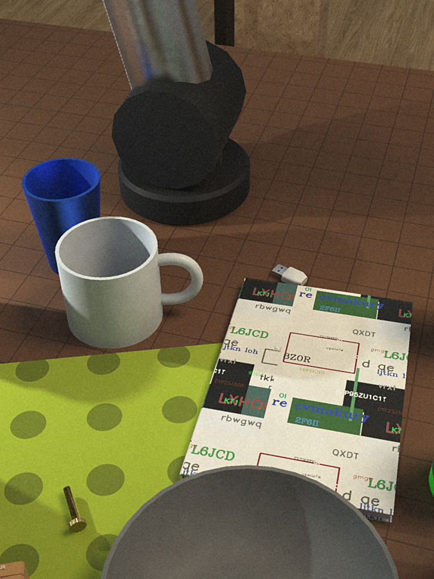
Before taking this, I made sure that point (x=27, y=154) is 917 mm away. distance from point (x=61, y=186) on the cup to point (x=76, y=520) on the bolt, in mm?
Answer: 327
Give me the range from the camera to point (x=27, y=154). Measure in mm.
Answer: 917
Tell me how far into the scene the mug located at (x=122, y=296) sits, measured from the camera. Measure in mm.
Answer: 648
